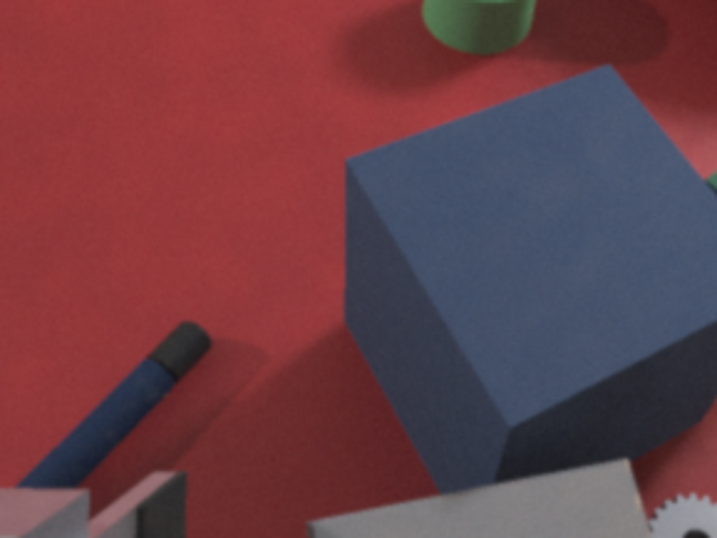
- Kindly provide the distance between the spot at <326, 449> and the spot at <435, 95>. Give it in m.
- roughly 0.104 m
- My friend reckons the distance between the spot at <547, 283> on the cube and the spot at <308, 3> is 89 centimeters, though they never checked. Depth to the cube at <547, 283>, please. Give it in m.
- roughly 0.184 m
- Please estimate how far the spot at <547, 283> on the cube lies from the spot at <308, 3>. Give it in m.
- roughly 0.151 m
